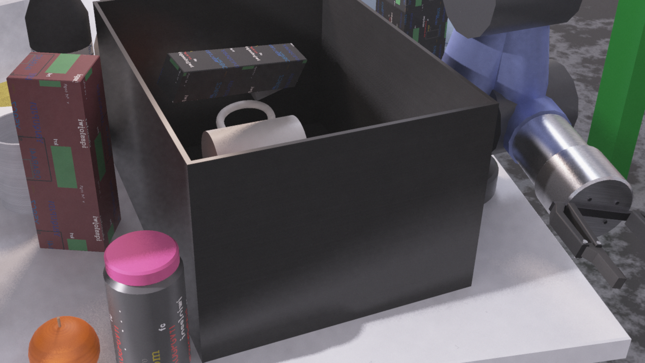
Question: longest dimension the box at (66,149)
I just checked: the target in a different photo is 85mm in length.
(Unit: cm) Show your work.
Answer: Depth ≈ 89.1 cm
Endpoints: (51, 53), (77, 250)
Size in the image = sqrt((77 - 51)^2 + (250 - 53)^2) = 199 px
Focal length ≈ 830 px
Actual size = depth * size in the image / focal length = 89.1 * 199 / 830 = 21.4 cm
